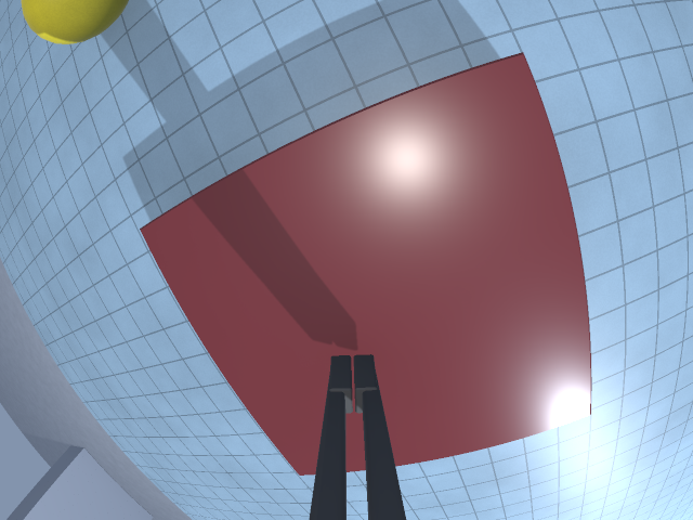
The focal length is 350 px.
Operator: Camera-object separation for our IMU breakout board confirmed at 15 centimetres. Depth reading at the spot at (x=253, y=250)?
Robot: The camera is 12.4 centimetres from the spot at (x=253, y=250).
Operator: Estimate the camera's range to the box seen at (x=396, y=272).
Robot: I'd estimate 11.8 centimetres.
